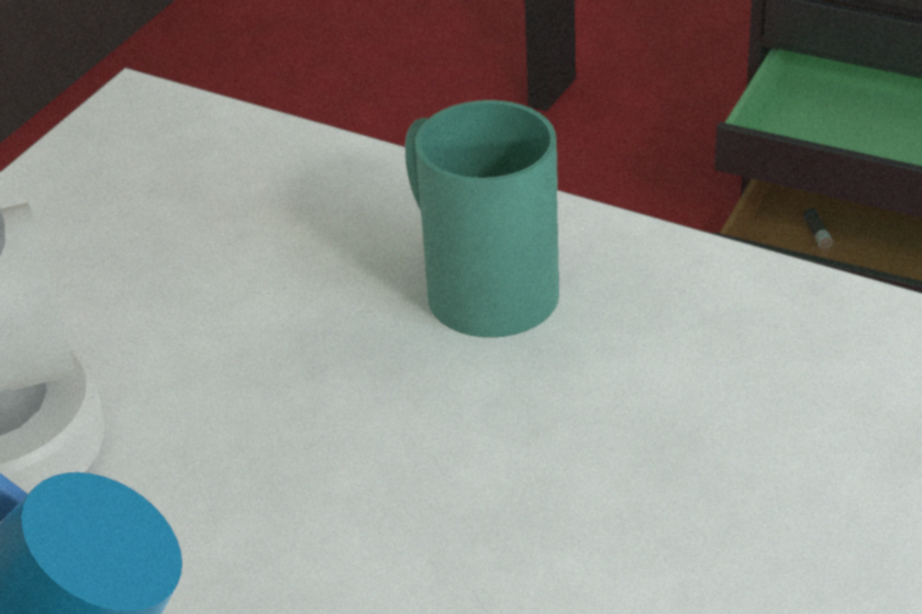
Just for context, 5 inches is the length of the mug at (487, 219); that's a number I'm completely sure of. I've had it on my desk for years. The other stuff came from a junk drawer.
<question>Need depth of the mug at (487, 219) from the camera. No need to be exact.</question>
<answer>The camera is 40 inches from the mug at (487, 219).</answer>
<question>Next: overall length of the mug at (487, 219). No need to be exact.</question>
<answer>It's 5 inches long.</answer>
